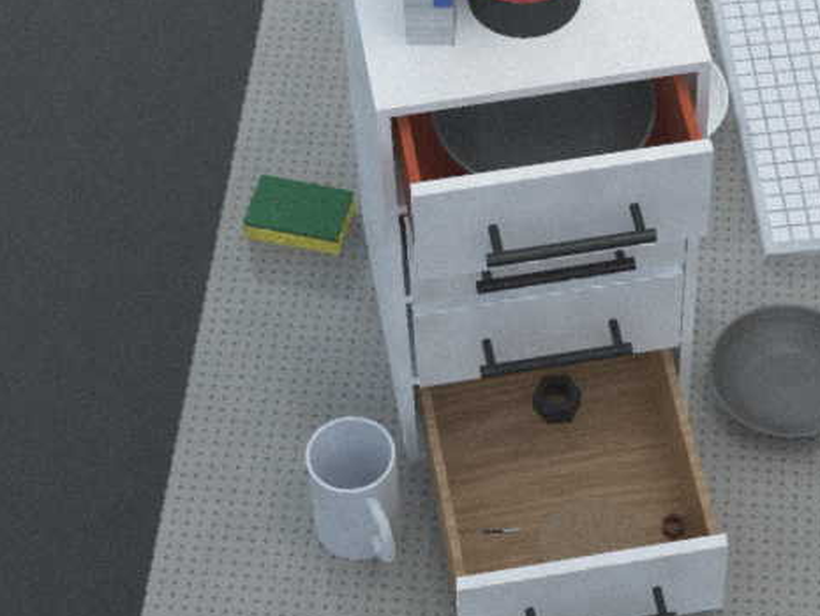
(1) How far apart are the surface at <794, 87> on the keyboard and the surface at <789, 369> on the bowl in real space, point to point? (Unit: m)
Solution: 0.33
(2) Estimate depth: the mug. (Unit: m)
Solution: 2.3
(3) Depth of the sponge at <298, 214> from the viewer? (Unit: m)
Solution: 2.48
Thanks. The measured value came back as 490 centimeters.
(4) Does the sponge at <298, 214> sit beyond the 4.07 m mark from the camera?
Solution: yes
